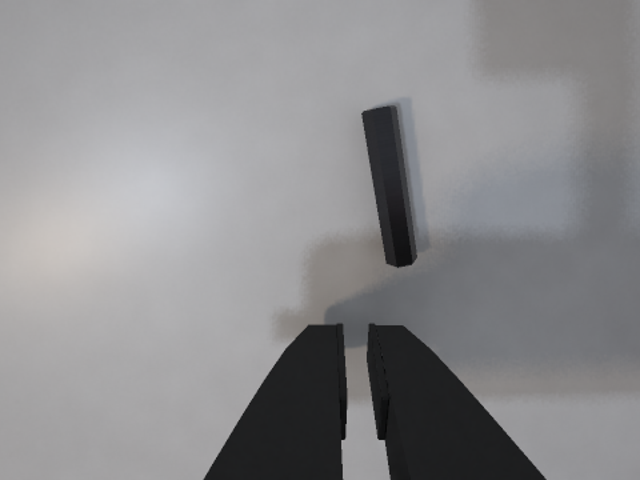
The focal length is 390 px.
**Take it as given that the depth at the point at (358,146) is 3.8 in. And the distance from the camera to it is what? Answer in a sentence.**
That's 3.8 in.

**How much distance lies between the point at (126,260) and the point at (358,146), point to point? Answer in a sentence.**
I get 2.6 in.

